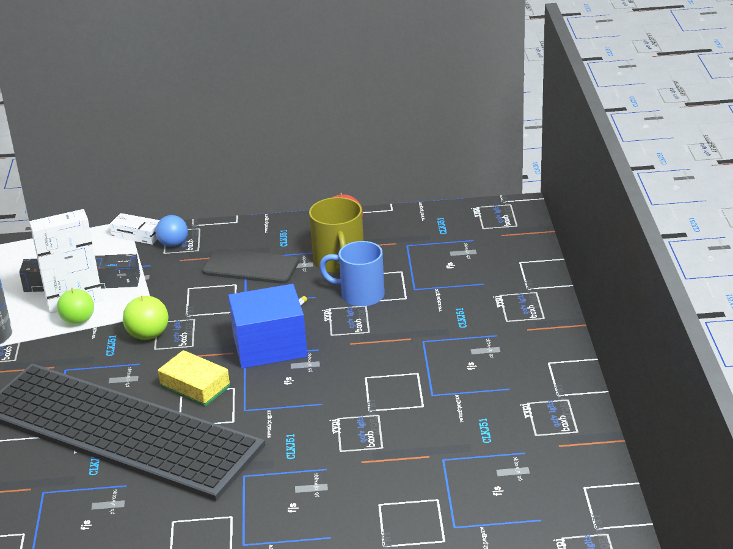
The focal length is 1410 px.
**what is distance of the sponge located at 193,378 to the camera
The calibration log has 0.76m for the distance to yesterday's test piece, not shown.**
The sponge located at 193,378 is at a depth of 2.14m.

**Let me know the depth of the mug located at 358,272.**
Relative to the camera, the mug located at 358,272 sits at a depth of 2.3m.

